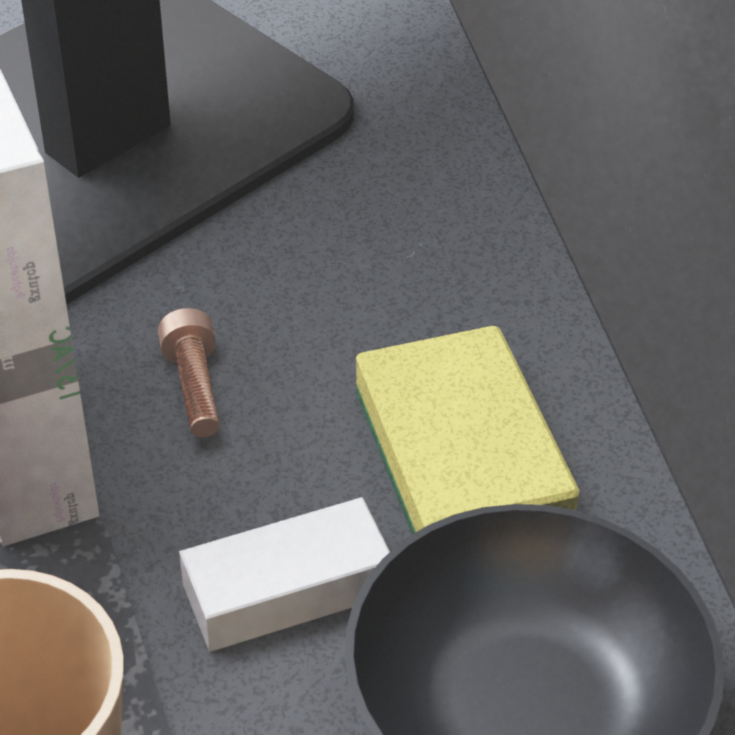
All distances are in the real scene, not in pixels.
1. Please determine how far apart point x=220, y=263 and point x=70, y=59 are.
The distance is about 10.9 centimetres.
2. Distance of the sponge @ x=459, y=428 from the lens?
Roughly 68.4 centimetres.
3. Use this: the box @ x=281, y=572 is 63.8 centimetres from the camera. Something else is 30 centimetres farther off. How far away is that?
That would be 93.8 centimetres.
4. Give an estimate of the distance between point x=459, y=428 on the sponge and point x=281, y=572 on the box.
Straight line: 9.6 centimetres.
